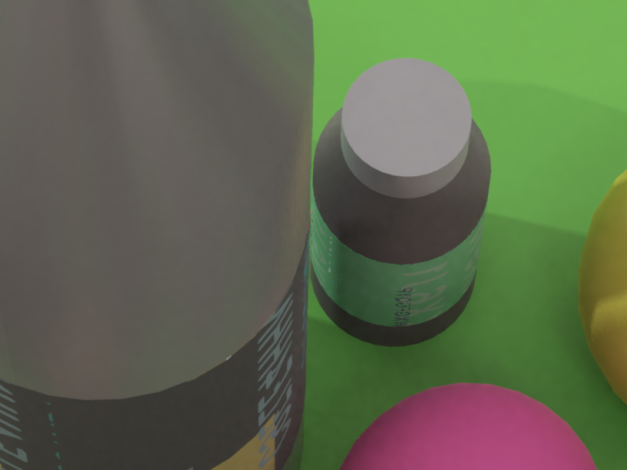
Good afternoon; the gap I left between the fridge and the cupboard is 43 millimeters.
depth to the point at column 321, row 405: 871 millimeters
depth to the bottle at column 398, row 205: 805 millimeters
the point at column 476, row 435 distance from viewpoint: 800 millimeters
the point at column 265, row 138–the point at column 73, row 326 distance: 59 millimeters
